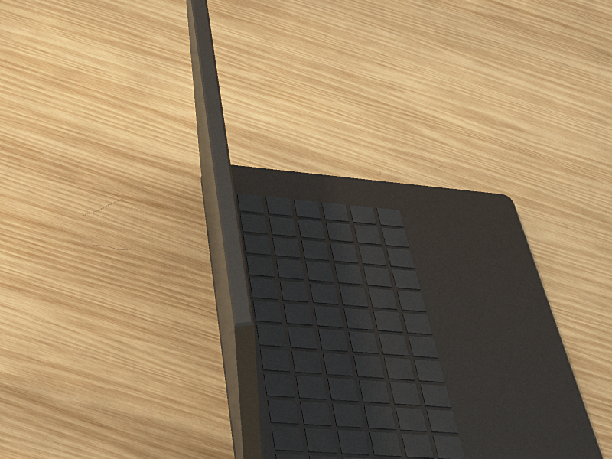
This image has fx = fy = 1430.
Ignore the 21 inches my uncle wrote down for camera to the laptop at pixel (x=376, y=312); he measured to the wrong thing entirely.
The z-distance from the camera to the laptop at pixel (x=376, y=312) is 34.5 inches.
